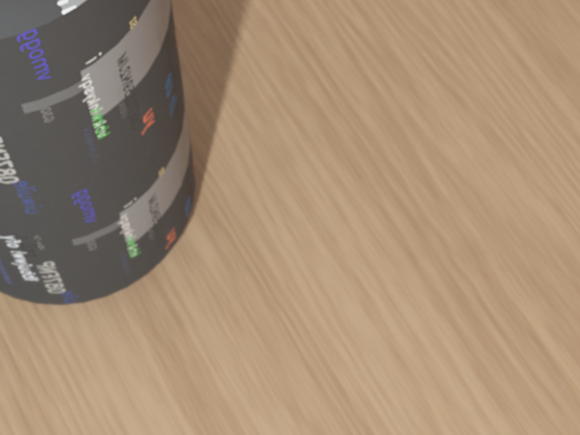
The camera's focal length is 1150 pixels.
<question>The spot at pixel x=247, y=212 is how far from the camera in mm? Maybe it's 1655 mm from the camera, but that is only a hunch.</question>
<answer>299 mm</answer>
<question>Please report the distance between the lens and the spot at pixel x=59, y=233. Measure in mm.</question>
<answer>246 mm</answer>
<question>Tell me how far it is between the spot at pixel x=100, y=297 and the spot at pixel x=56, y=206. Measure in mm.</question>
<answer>51 mm</answer>
